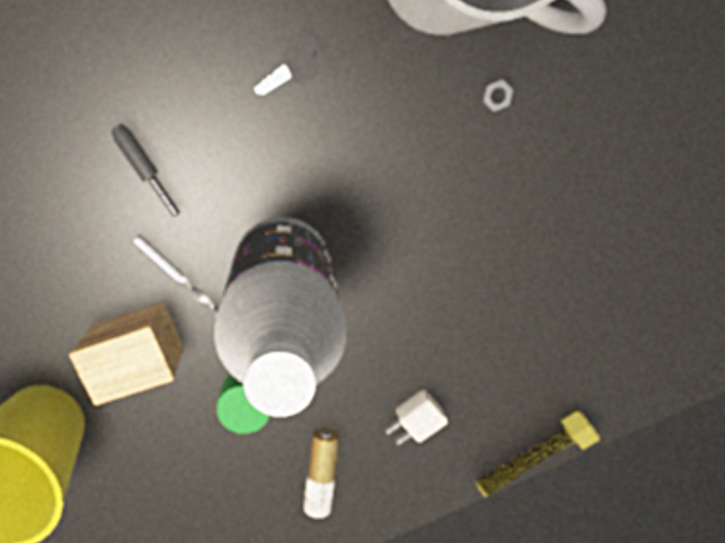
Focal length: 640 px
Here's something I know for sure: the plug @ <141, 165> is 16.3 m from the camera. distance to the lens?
16.3 m can't be right. It looks like about 16.3 inches.
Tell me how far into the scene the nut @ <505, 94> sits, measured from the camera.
It's 17.2 inches away.
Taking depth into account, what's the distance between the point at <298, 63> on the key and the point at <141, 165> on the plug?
Roughly 4.7 inches in a straight line.
